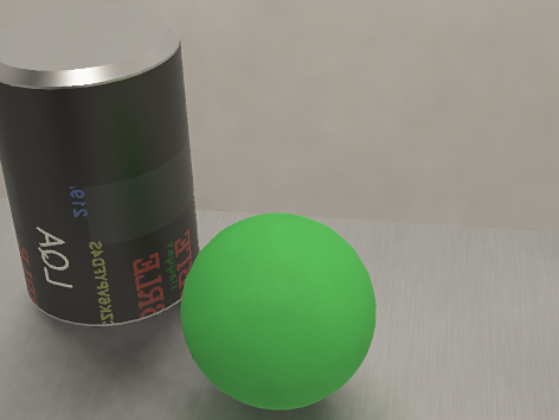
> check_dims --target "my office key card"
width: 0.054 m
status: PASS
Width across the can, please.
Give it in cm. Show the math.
Distance: about 35.5 cm
Edge pixels: (5, 185), (190, 148)
Apparent span = sqrt((190 - 5)^2 + (185 - 148)^2) = 189 px
Focal length: about 940 px
Physical span = distance * apparent span / focal length = 35.5 * 189 / 940 = 7.1 cm
